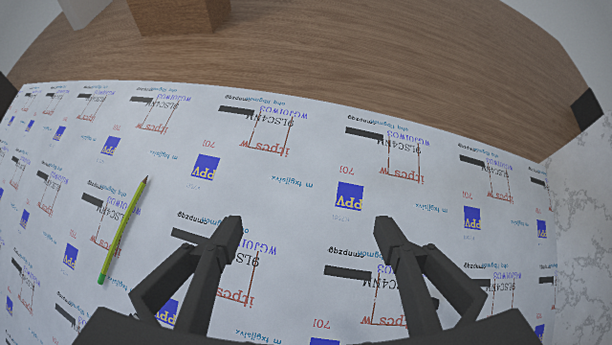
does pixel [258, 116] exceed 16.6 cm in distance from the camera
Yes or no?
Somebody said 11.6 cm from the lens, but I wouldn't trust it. Yes.
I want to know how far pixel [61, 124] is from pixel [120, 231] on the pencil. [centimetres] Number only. 28
